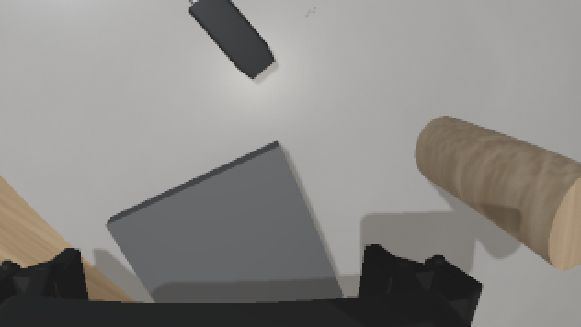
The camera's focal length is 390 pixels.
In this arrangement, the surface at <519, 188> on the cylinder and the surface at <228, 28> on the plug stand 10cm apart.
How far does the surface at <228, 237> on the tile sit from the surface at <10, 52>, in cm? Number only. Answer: 10.8
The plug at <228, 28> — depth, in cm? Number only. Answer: 12.1
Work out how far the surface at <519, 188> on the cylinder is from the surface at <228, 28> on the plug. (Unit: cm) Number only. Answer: 10
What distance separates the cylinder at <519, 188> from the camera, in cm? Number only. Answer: 9.2
